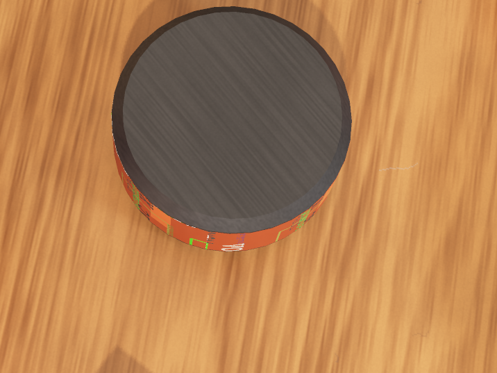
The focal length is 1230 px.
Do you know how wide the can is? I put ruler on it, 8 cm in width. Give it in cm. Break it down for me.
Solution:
True size = 8.0 cm, as given
No estimate is needed, so the answer is 8.0 cm.
